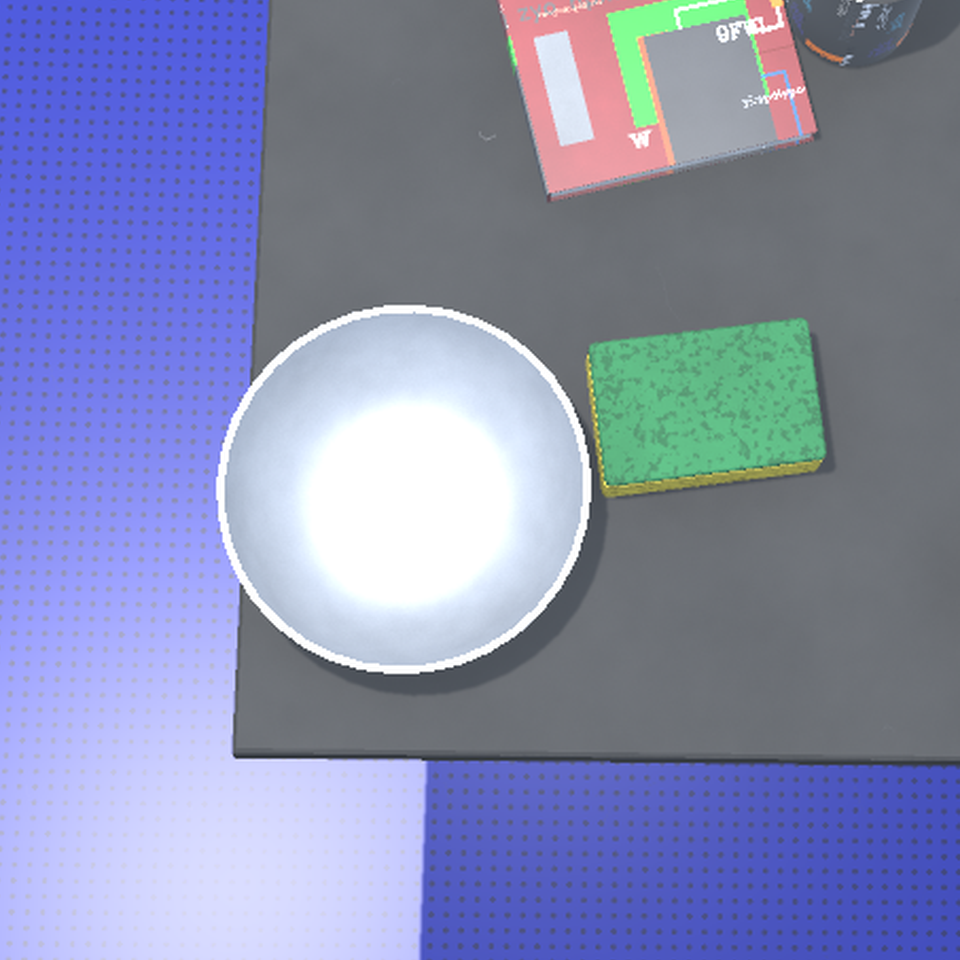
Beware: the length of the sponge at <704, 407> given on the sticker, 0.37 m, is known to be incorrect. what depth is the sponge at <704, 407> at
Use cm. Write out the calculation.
Real span: about 10.3 cm
Opposite edges: (594, 420), (817, 392)
Apparent span = sqrt((817 - 594)^2 + (420 - 392)^2) = 225 px
Focal length: about 3800 px
Depth = focal length * real span / apparent span = 3800 * 10.3 / 225 = 174.0 cm
